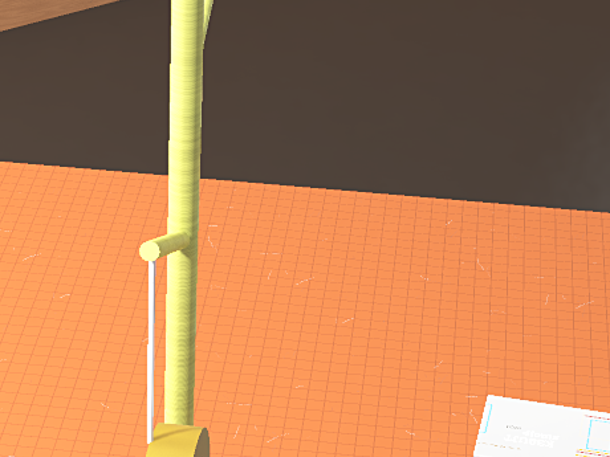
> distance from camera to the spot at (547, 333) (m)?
The spot at (547, 333) has a depth from the camera of 1.67 m.
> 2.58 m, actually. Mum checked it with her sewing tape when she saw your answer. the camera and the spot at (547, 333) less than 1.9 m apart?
no
